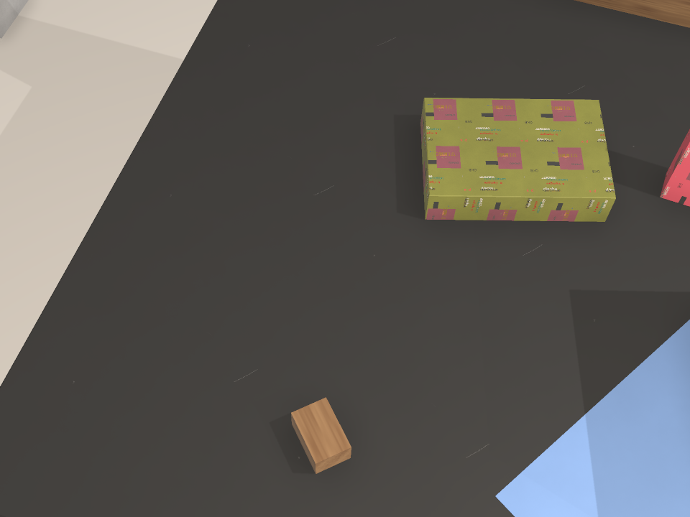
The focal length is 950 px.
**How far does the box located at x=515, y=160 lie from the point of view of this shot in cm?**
About 105.2 cm.

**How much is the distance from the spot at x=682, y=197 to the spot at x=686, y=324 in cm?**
About 15.6 cm.

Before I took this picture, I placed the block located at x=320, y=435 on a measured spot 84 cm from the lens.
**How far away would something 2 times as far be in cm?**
168 cm.

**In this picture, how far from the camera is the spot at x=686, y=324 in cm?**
About 93.6 cm.

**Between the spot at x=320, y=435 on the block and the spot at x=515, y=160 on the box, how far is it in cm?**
About 35.3 cm.

